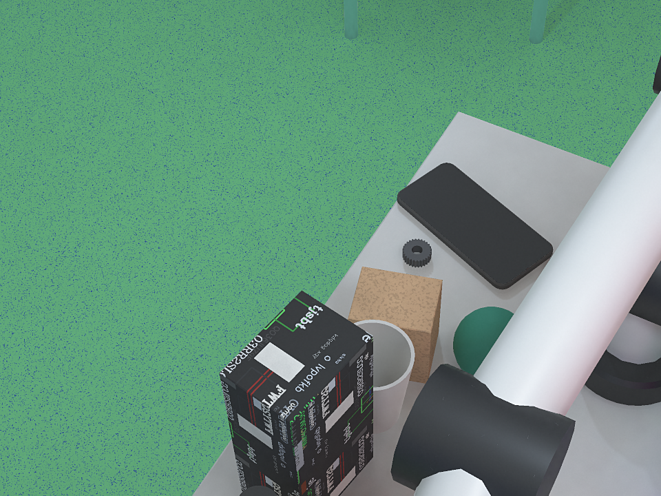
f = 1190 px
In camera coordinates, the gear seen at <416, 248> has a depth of 113 cm.
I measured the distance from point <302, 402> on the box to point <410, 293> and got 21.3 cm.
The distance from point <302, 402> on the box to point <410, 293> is 21.3 cm.
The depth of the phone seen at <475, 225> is 114.4 cm.
